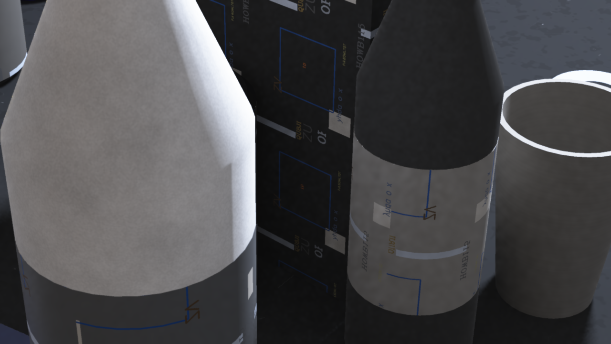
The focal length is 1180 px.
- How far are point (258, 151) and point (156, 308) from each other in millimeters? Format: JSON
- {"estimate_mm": 228}
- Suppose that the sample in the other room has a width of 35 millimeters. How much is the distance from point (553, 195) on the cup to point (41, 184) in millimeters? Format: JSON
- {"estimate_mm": 266}
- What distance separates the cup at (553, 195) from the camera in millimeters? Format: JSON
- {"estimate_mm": 521}
